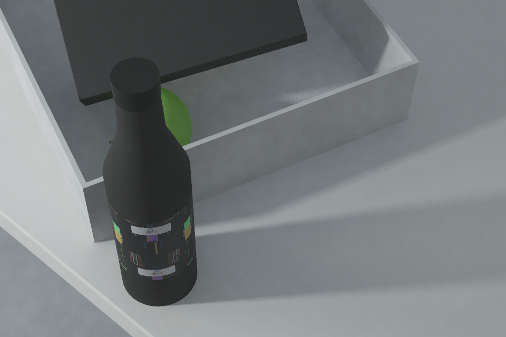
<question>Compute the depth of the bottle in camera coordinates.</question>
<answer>632 mm</answer>
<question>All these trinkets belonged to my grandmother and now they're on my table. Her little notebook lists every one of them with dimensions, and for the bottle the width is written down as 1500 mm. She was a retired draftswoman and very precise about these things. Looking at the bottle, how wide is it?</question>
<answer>That 1500 mm doesn't fit this picture. I'd estimate 58 mm.</answer>
